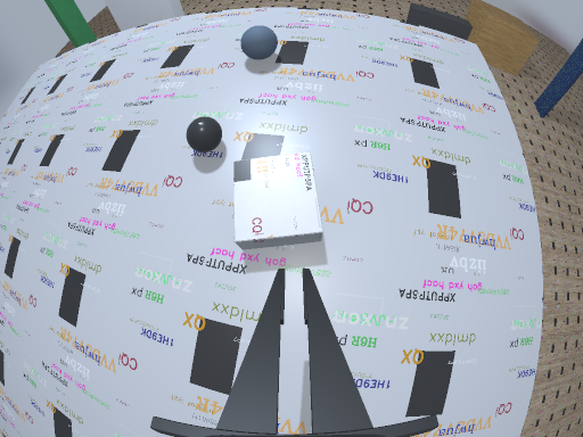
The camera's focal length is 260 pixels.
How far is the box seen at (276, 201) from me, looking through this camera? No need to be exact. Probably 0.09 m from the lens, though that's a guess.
About 0.23 m from the camera.

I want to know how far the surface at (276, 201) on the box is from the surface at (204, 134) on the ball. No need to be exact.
Estimated: 0.11 m.

